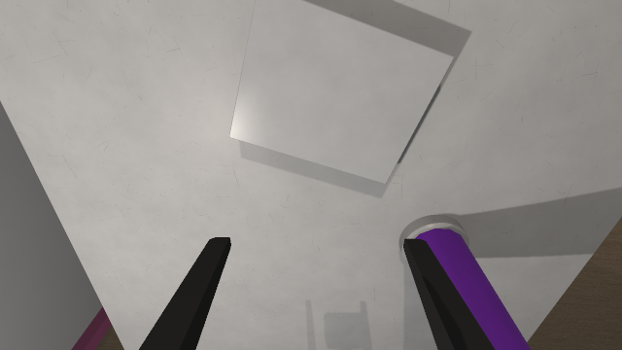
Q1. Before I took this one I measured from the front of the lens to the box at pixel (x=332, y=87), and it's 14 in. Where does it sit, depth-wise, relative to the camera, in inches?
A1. 14 in

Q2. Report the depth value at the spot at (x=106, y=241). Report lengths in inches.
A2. about 22 in

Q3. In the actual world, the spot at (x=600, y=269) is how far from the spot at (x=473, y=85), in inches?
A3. about 101 in

